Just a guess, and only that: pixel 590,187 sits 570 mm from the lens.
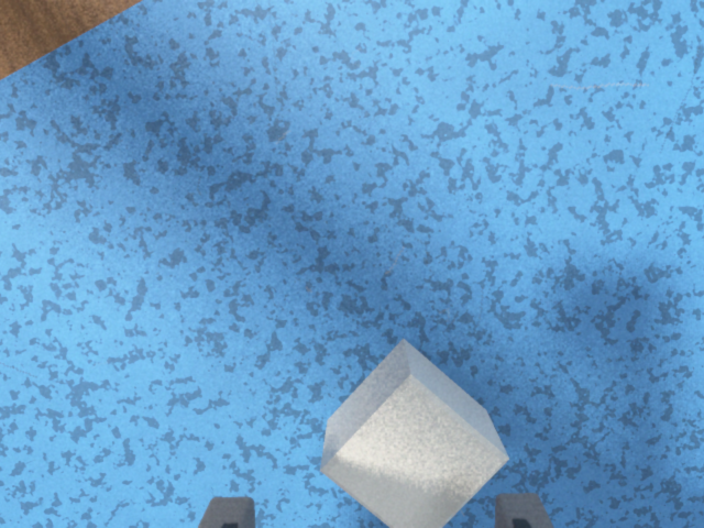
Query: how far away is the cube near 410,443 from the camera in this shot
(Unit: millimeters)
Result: About 164 mm
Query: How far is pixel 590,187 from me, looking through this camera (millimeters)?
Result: About 187 mm
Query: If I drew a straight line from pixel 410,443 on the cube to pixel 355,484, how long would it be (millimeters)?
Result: About 18 mm
